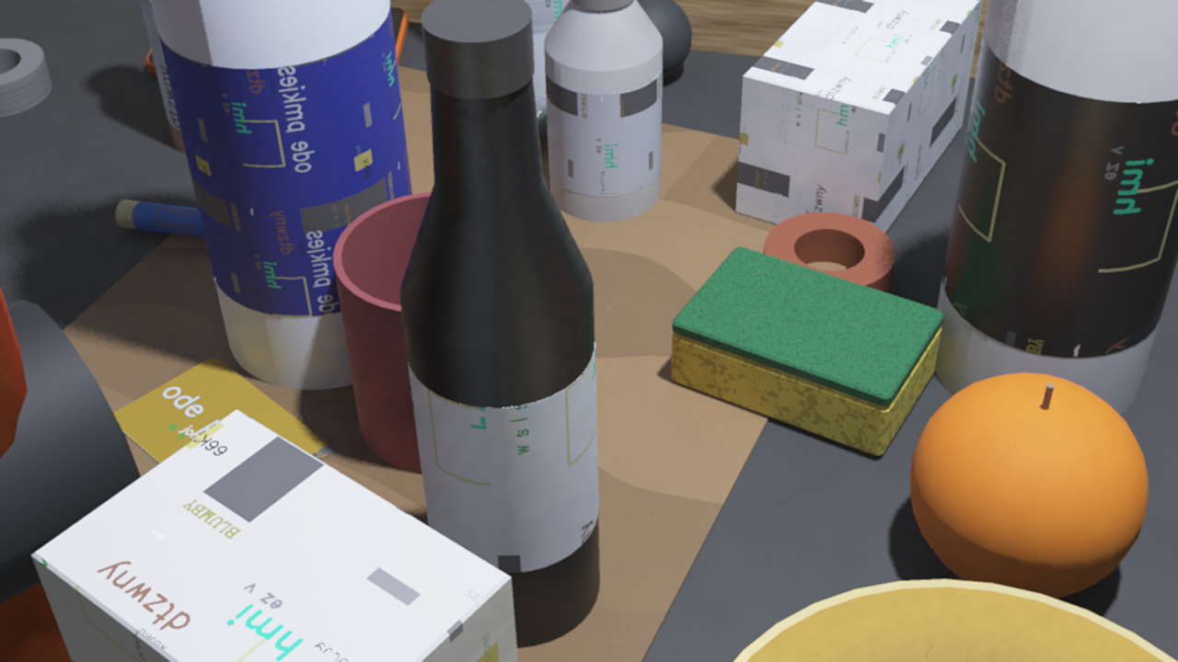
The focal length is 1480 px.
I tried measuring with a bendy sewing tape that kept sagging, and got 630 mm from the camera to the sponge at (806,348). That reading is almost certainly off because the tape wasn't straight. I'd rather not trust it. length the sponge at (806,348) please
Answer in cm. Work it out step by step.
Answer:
Depth ≈ 61.2 cm
Edges: (688, 302), (923, 388)
Apparent size = √((923 - 688)² + (388 - 302)²) = 250 px
Real size = depth × apparent size / focal length = 61.2 × 250 / 1480 = 10.3 cm
